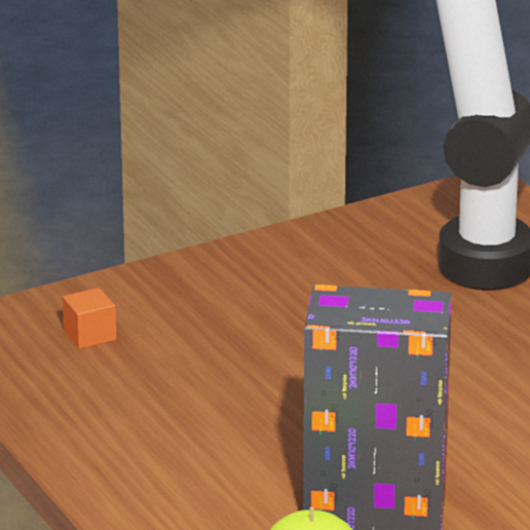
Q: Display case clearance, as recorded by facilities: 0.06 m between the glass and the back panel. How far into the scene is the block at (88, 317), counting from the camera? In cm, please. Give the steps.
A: Physical size ≈ 4.1 cm
Endpoints: (63, 324), (114, 312)
Size in the image = √((114 − 63)² + (324 − 312)²) = 52 px
Focal length ≈ 2790 px
Distance = focal length × physical size / size in the image = 2790 × 4.1 / 52 = 220.0 cm
